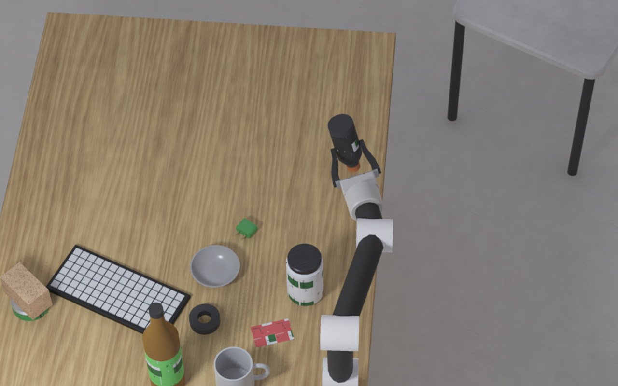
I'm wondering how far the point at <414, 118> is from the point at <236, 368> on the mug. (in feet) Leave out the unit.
4.6
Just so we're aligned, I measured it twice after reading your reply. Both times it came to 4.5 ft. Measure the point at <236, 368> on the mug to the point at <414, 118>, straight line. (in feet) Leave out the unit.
4.5
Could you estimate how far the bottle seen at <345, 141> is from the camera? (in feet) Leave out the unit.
11.8
